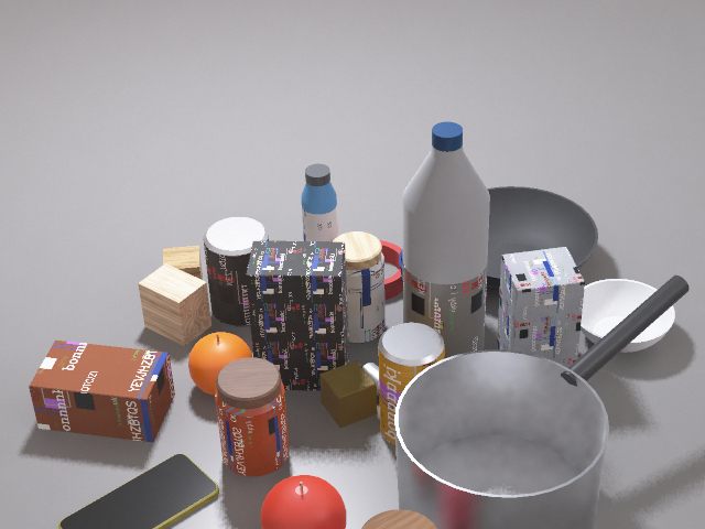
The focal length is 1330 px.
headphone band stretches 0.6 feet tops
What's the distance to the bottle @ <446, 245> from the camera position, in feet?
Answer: 4.3 feet
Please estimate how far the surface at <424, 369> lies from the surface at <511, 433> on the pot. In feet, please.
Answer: 0.5 feet
